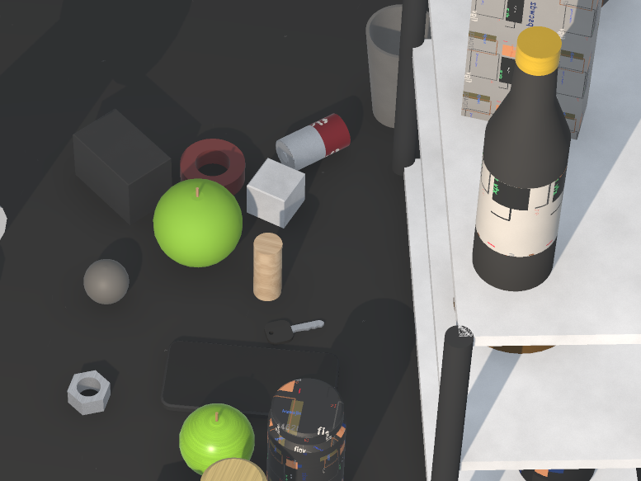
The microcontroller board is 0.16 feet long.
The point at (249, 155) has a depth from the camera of 8.3 feet.
